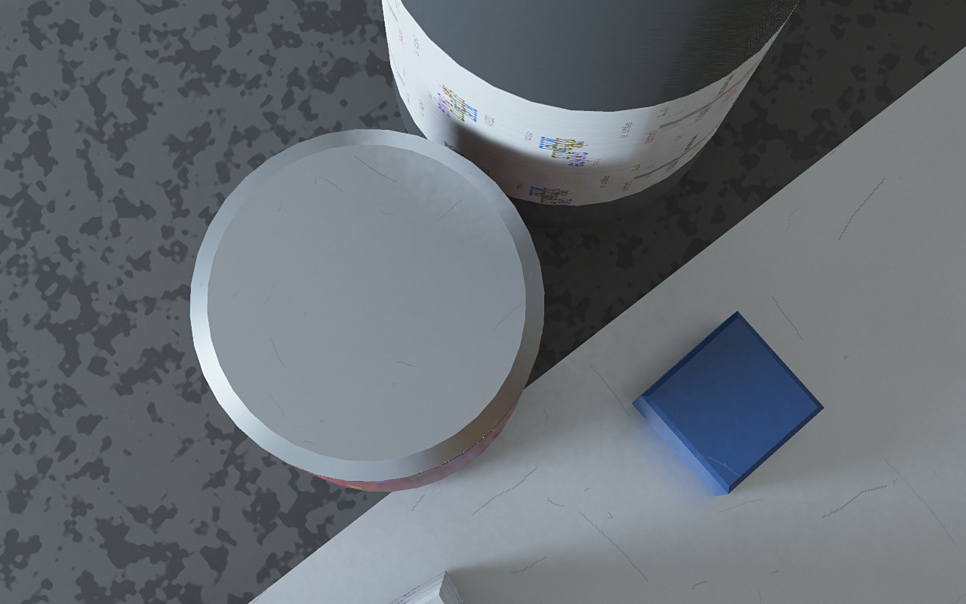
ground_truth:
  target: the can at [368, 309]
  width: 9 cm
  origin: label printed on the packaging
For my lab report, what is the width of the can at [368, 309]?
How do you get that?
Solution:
Physical span = 9.0 cm (your figure)
So the width is 9.0 cm.
